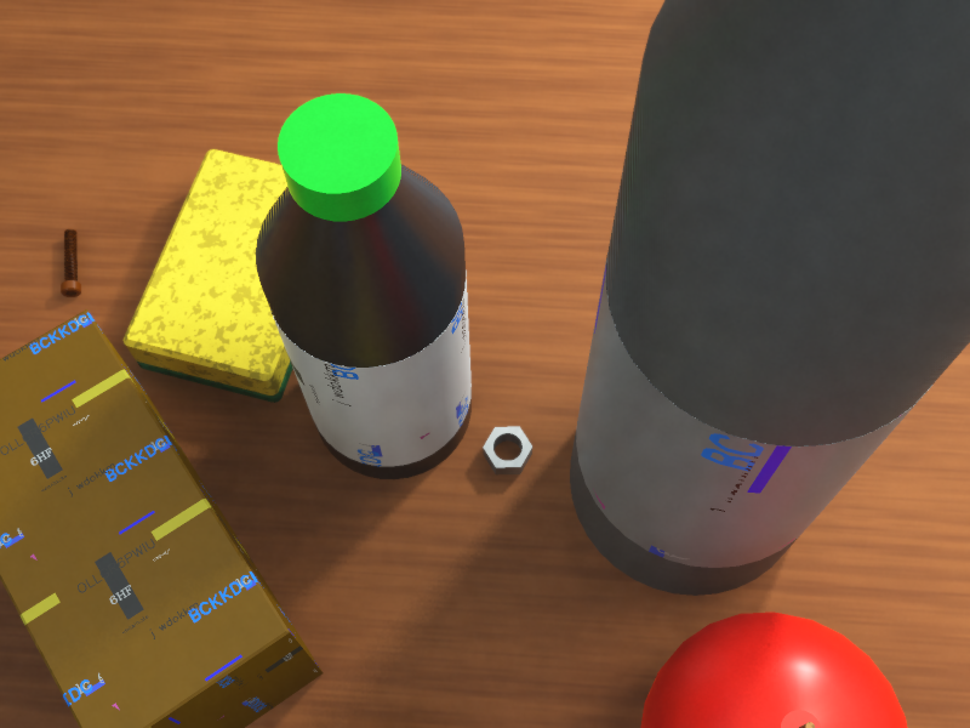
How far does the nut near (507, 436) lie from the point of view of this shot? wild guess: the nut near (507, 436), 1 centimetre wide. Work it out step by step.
Actual size ≈ 1.8 cm
Edge pixels: (483, 450), (531, 450)
Size in the image = 531 - 483 = 48 px
Focal length ≈ 1150 px
Distance = focal length × actual size / size in the image = 1150 × 1.8 / 48 = 43.1 cm
